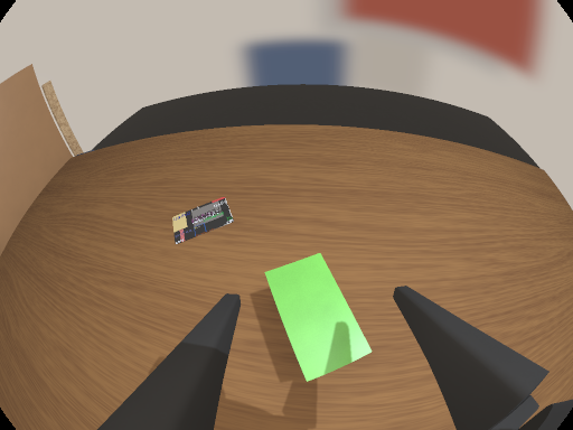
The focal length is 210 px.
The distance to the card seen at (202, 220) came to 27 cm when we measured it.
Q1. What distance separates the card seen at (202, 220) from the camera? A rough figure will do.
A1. 27 cm.

